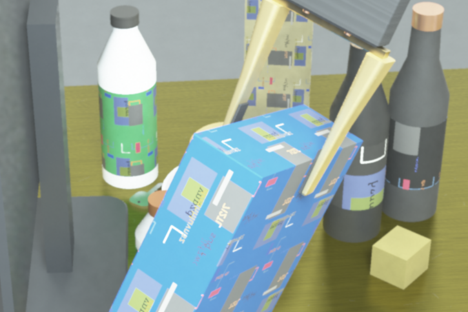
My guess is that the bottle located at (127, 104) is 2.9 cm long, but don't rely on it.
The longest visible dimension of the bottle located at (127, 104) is 20.4 cm.
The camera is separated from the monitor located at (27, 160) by 113.8 cm.
